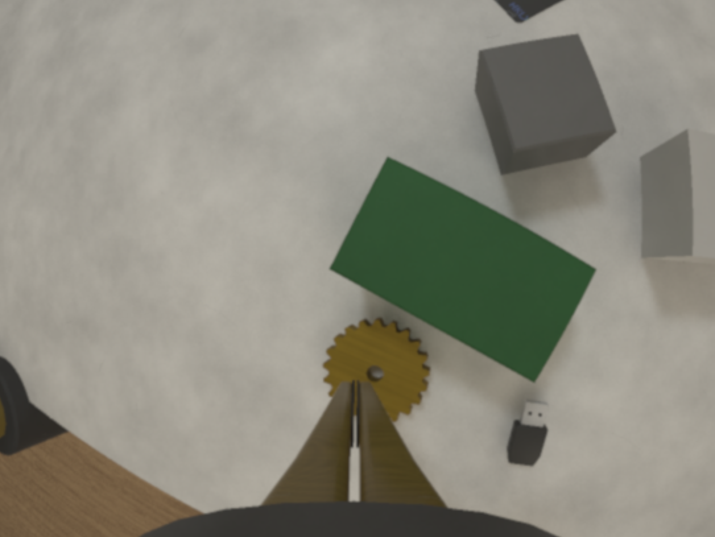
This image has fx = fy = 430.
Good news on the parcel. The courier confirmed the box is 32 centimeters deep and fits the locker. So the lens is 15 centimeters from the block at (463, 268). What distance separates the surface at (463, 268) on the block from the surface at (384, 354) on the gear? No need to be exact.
7 centimeters

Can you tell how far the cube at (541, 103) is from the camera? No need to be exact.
15 centimeters

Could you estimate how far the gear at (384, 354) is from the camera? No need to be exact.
21 centimeters

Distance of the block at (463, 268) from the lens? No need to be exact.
15 centimeters

